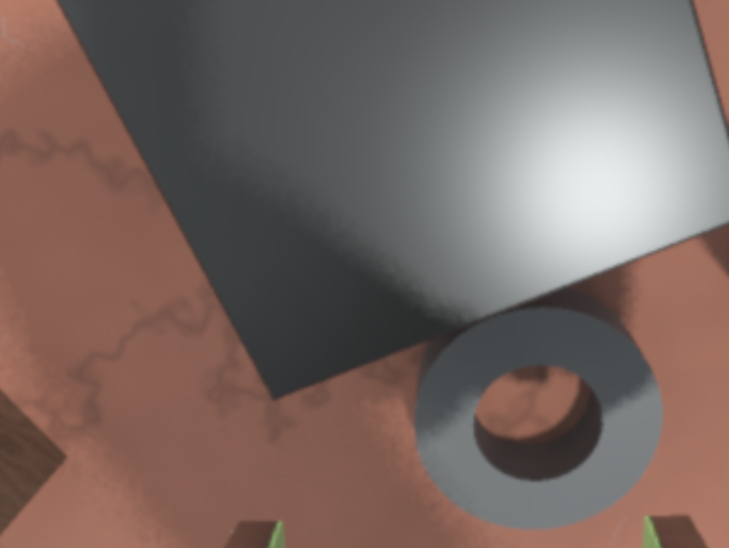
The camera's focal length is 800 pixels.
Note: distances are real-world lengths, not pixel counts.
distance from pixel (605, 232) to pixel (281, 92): 4.9 centimetres.
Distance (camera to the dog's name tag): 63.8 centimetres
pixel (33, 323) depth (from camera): 21.7 centimetres.
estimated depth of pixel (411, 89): 11 centimetres.
